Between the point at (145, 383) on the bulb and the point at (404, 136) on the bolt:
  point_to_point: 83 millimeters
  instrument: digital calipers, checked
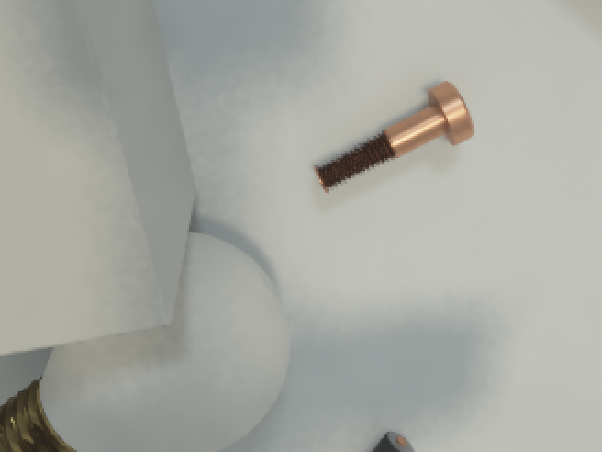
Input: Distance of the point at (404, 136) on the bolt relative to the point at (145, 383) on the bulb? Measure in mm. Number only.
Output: 83
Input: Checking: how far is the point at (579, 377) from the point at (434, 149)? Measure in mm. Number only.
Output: 89
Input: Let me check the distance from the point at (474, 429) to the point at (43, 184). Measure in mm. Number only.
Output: 164
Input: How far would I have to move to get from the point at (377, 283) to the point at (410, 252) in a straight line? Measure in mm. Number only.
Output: 13
